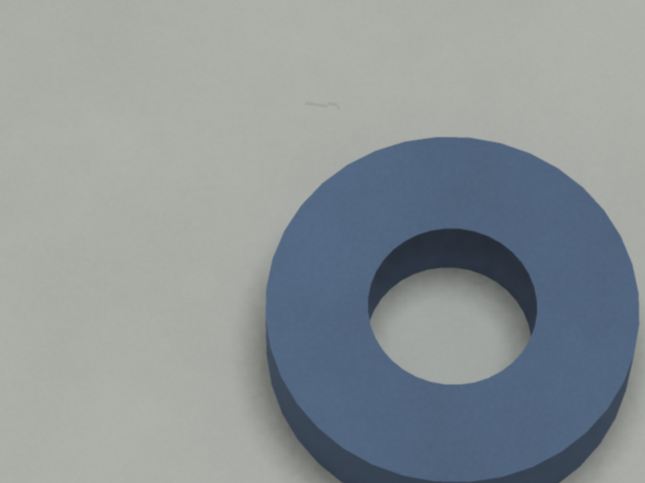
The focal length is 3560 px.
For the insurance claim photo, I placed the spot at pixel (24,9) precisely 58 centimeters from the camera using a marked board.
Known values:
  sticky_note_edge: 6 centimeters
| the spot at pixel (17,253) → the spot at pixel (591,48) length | 10 centimeters |
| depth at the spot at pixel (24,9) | 58 centimeters |
